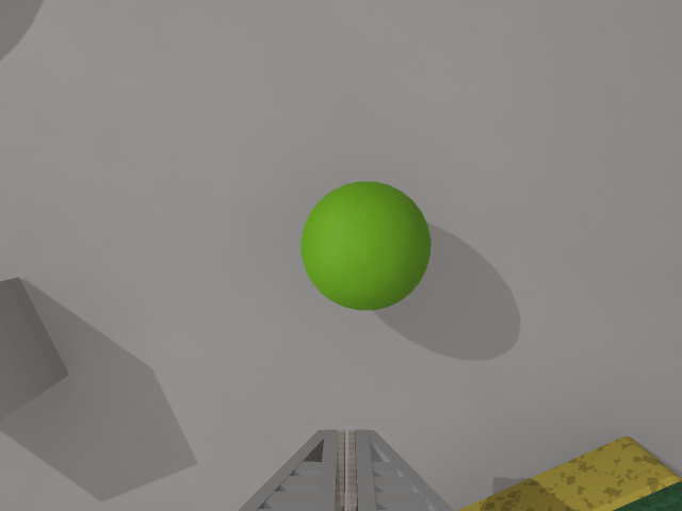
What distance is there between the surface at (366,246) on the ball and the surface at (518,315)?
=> 7.6cm
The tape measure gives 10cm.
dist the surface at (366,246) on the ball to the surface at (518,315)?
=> 10cm
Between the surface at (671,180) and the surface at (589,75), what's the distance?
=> 6.2cm
